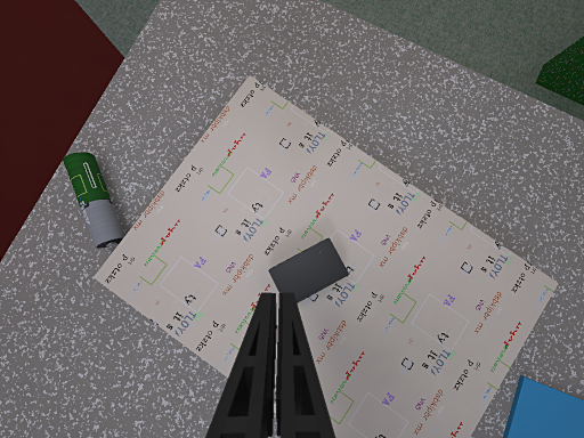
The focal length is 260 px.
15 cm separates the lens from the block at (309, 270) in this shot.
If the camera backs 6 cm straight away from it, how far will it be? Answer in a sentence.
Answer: That comes to 21 cm.
